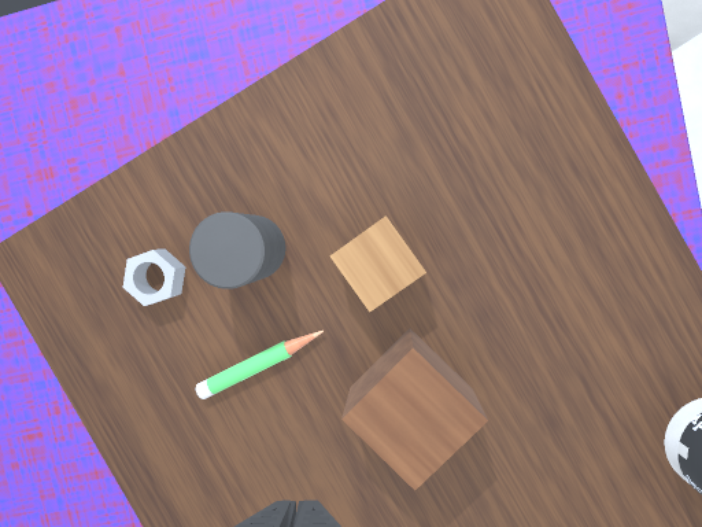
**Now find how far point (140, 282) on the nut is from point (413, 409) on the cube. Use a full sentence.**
Going straight from point (413, 409) on the cube to point (140, 282) on the nut covers 19.4 cm.

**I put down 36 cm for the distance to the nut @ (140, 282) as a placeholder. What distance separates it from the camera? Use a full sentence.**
The z-distance from the camera to the nut @ (140, 282) is 32.9 cm.

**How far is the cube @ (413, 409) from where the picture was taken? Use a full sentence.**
Seen from the camera, the cube @ (413, 409) lies at a depth of 27.1 cm.

